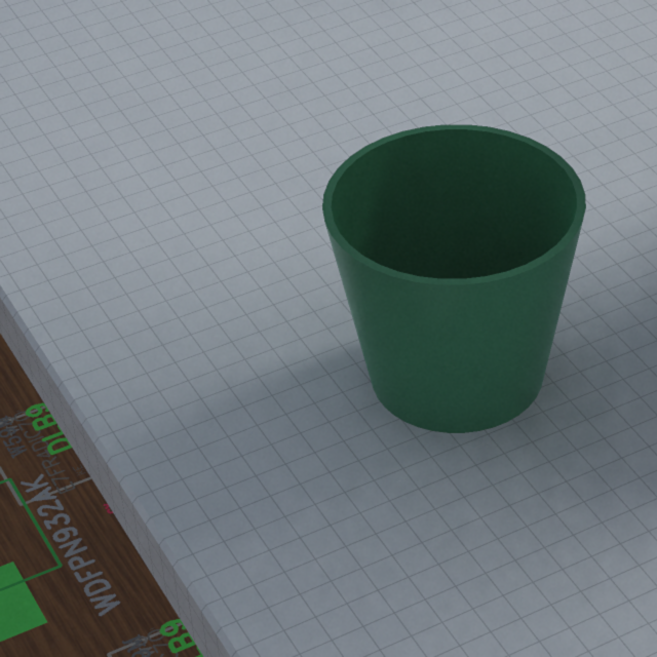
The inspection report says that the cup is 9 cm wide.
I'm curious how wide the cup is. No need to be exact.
Measured across, the cup comes to 9 cm.
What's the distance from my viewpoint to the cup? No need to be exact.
The distance from the camera to the cup is 86 cm.
